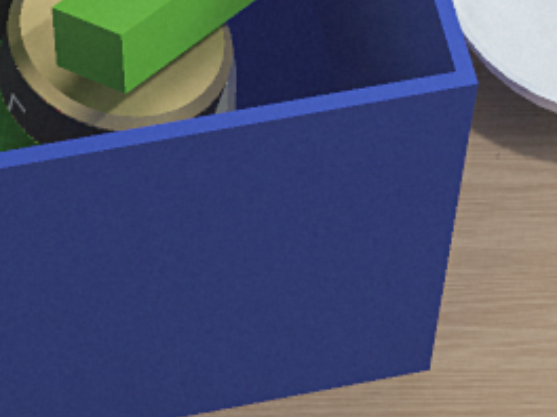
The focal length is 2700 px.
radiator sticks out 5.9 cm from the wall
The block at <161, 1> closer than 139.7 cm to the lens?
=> Yes
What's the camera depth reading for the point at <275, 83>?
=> 115 cm
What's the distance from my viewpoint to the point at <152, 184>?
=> 90.8 cm
